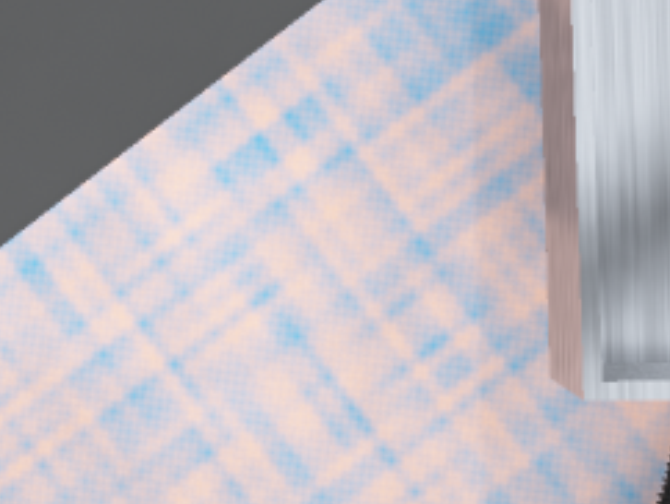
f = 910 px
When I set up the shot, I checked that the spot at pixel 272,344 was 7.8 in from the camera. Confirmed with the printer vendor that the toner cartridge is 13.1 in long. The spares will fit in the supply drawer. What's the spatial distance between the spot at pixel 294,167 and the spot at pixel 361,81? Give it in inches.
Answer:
0.9
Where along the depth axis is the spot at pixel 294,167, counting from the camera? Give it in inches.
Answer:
7.7
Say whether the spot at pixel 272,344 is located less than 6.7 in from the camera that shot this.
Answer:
no
